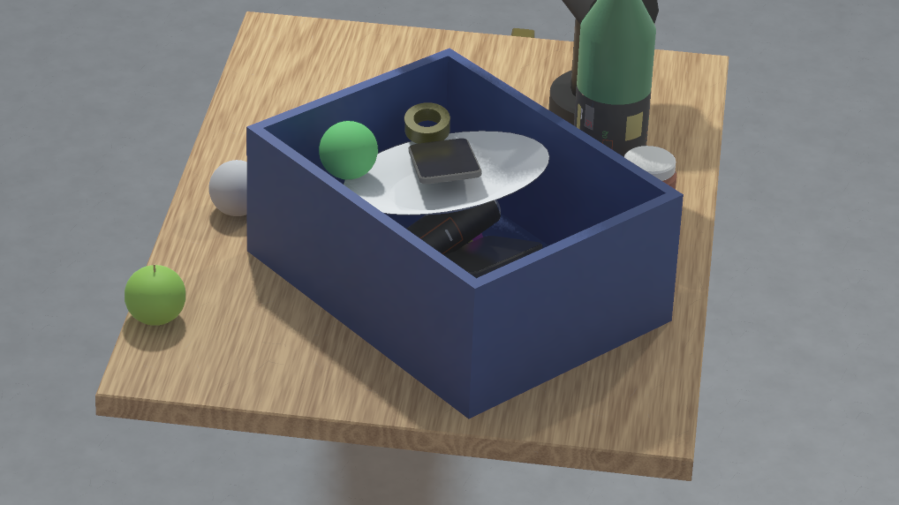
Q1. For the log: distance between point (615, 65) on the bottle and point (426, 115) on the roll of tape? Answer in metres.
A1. Around 0.23 m.

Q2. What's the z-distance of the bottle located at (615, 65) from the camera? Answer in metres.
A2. I'd estimate 3.24 m.

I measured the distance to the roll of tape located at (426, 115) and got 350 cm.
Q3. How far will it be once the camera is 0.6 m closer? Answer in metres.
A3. It works out to 2.9 m.

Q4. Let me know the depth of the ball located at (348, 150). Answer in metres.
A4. The camera is 3.36 m from the ball located at (348, 150).

